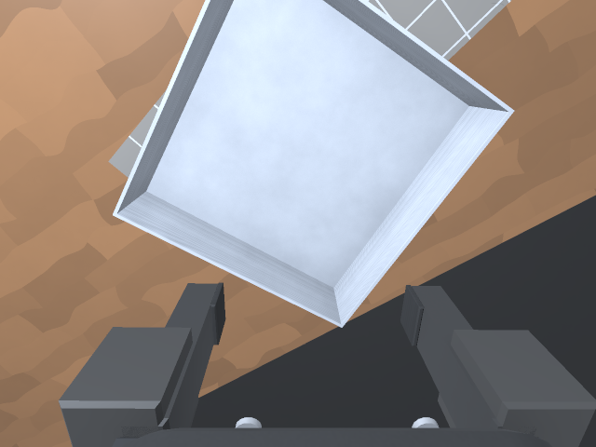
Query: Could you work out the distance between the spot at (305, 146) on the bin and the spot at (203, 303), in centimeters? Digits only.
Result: 33.3
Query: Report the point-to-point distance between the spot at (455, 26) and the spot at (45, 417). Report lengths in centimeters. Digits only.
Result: 83.4
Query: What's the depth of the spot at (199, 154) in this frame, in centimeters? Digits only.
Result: 42.2
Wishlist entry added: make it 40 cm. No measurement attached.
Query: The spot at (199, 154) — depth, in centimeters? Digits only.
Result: 42.2
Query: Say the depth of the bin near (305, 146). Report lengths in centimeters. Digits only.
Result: 42.1
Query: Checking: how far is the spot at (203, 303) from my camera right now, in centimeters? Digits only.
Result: 11.2
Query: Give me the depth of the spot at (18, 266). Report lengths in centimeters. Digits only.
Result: 47.9
